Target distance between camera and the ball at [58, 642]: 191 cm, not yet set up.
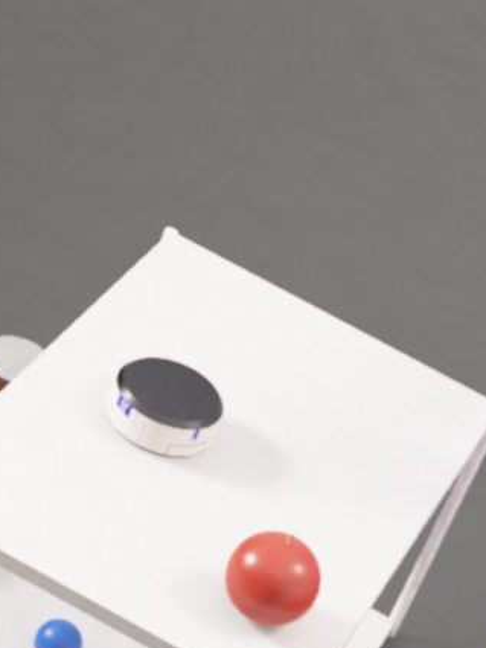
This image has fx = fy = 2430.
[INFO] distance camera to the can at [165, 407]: 179 cm.
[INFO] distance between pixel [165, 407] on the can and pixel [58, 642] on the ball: 25 cm.
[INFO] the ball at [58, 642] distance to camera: 193 cm.
